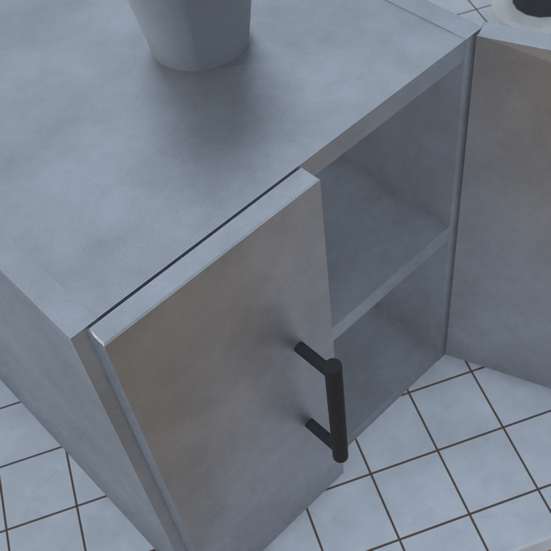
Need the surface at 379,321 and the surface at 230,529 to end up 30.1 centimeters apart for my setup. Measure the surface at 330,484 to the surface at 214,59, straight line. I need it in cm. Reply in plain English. I'd say 36.6 centimeters.
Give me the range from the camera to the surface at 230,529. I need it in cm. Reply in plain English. It's roughly 62.2 centimeters from the lens.
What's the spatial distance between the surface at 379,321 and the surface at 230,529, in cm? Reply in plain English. Roughly 25.8 centimeters in a straight line.
